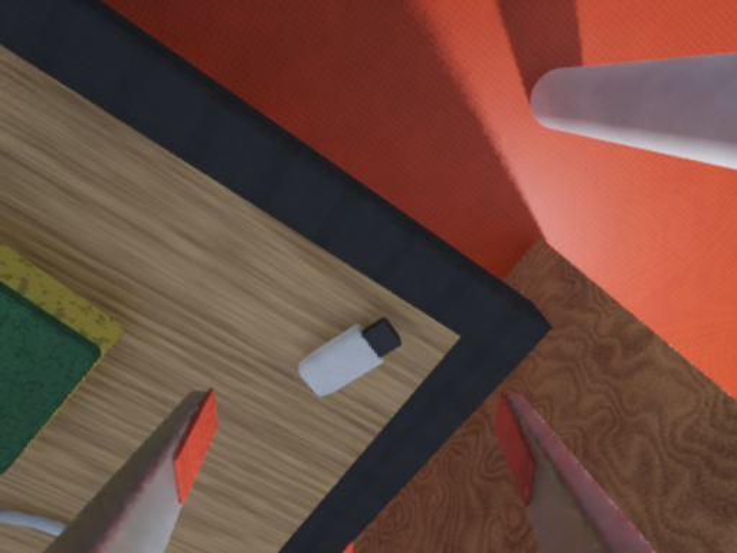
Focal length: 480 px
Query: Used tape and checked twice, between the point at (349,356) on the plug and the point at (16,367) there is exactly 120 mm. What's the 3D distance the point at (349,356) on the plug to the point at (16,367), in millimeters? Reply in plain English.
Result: It comes to 120 mm.
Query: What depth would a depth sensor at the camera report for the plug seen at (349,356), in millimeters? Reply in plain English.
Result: 190 mm.
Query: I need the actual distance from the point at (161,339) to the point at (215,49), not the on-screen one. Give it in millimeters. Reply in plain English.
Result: Straight line: 673 mm.
